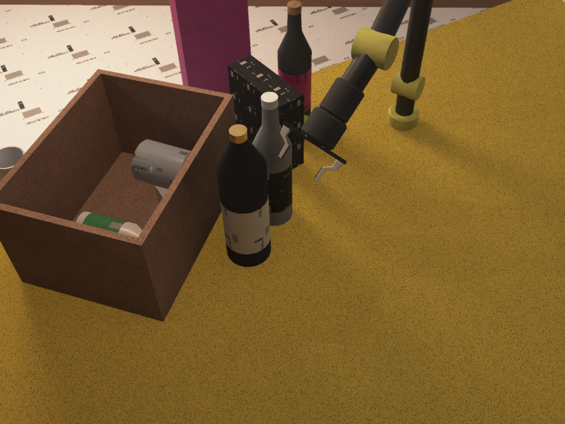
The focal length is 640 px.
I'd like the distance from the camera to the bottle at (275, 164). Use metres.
1.194
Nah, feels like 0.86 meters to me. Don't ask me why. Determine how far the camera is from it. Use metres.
1.194
